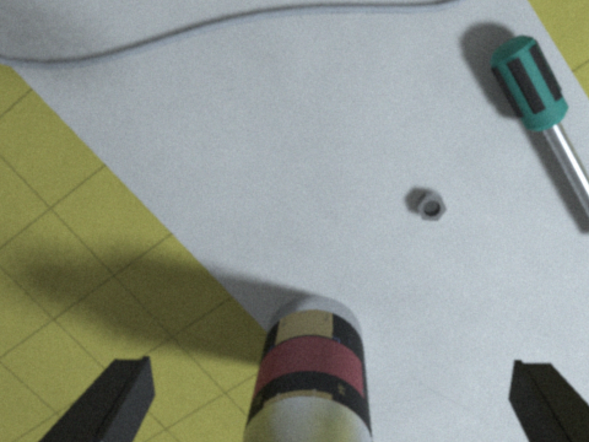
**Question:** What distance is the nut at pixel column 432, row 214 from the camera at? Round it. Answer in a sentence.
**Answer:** The nut at pixel column 432, row 214 has a depth from the camera of 25 cm.

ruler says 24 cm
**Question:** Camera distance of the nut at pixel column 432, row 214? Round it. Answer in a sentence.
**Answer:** In camera coordinates, the nut at pixel column 432, row 214 has a depth of 24 cm.

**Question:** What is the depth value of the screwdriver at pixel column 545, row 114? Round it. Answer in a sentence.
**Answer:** The screwdriver at pixel column 545, row 114 sits 20 cm from the camera.

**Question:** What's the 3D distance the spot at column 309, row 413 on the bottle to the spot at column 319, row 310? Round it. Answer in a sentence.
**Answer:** Between the spot at column 309, row 413 on the bottle and the spot at column 319, row 310, the distance is 7 cm.

